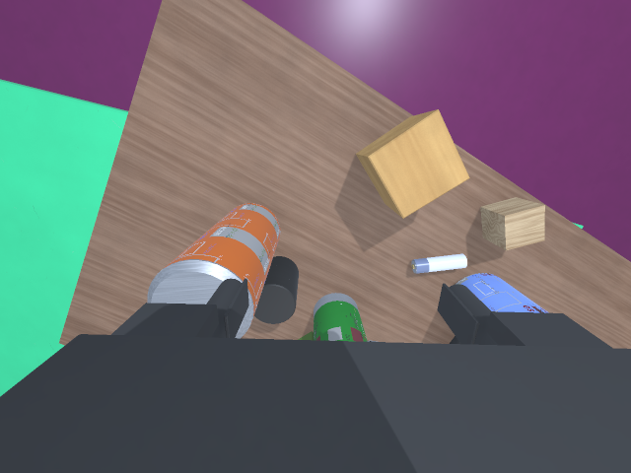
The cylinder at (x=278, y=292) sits 8.4 in from the camera.
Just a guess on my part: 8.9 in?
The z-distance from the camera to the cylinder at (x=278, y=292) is 8.4 in.
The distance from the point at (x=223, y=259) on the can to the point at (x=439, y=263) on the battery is 8.3 in.
